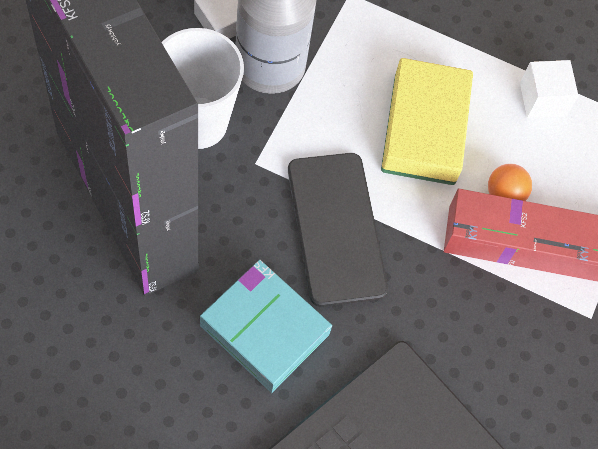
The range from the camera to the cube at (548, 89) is 1063 mm.
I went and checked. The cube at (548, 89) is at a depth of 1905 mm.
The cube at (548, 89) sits 1905 mm from the camera.
